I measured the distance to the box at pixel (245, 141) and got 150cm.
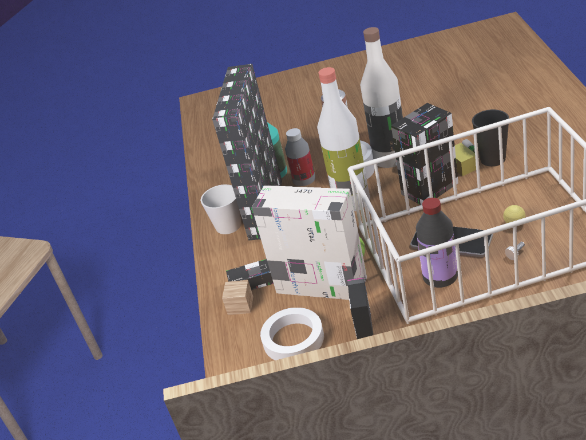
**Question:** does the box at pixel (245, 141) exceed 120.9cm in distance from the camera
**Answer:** yes

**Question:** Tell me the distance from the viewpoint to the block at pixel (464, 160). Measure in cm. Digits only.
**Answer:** 165.4

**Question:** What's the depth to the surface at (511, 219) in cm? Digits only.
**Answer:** 150.4

